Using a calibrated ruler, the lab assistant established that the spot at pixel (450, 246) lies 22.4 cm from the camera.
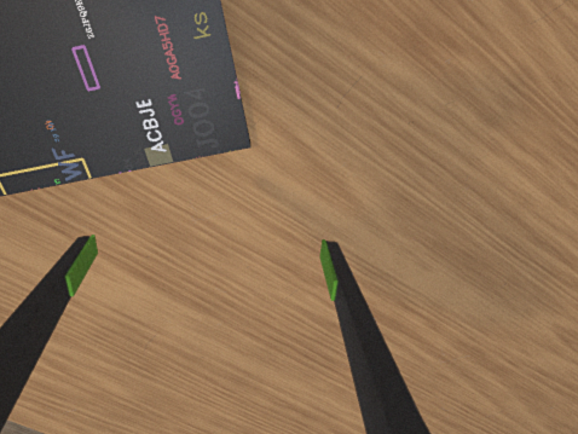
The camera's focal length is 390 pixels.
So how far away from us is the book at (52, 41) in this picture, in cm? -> Approximately 14.3 cm
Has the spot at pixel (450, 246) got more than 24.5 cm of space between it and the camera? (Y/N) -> N
